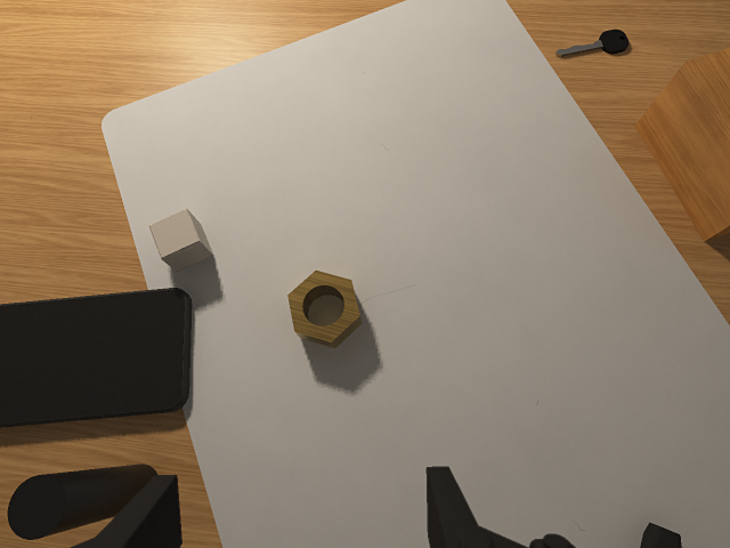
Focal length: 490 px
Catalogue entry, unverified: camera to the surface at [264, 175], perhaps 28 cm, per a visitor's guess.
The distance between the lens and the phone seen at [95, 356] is 29 cm.
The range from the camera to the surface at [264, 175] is 34 cm.
